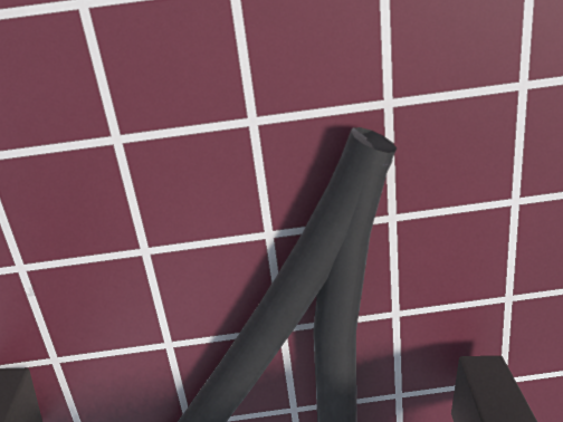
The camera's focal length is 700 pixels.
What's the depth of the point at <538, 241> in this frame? approx. 0.102 m
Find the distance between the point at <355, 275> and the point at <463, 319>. approx. 0.024 m
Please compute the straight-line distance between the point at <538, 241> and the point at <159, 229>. approx. 0.055 m
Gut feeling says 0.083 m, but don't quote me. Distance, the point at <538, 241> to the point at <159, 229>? approx. 0.055 m
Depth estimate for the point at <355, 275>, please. approx. 0.095 m
